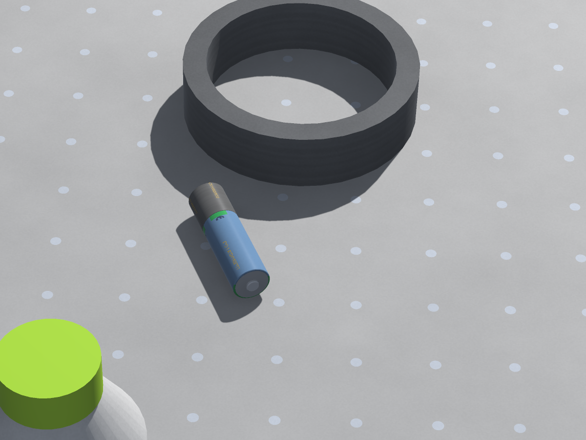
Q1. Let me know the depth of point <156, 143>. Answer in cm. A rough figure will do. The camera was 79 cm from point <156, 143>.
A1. 79

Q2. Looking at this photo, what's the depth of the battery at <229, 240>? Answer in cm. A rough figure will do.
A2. 73

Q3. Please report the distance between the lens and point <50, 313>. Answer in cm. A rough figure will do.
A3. 72

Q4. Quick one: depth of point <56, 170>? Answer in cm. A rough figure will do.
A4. 78

